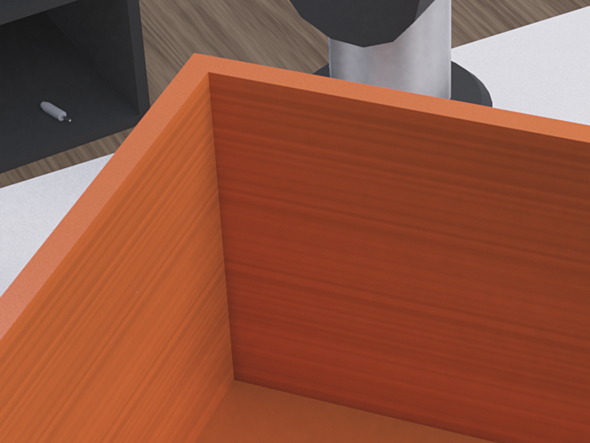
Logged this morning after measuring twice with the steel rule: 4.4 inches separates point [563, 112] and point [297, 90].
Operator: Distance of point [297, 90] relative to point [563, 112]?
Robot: 4.4 inches
